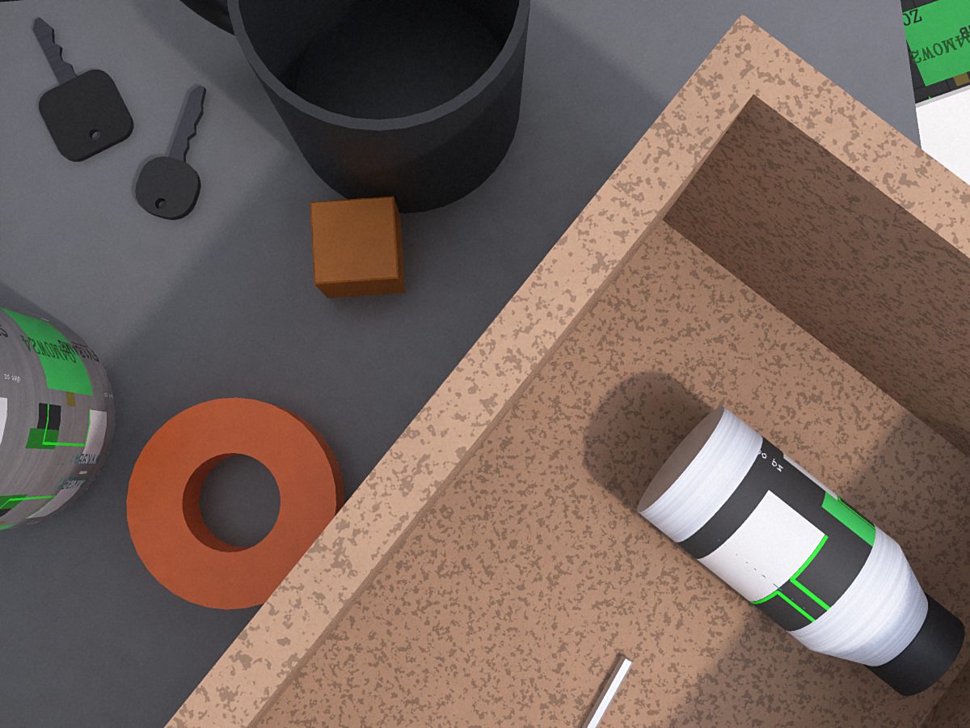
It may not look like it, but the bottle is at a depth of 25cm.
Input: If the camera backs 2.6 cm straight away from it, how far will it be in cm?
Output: 27.6 cm
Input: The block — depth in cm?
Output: ~27.5 cm
